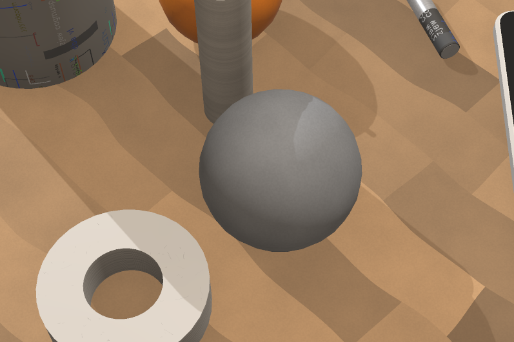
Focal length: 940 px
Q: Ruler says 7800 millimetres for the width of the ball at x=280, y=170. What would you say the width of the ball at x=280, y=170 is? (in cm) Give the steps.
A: 7800 millimetres can't be right, so I'll go by the picture.
Distance from the camera ~ 37.4 cm
Edge pixels: (198, 170), (361, 170)
Span in the image = 361 - 198 = 163 px
Real span = distance from the camera * span in the image / focal length = 37.4 * 163 / 940 = 6.5 cm
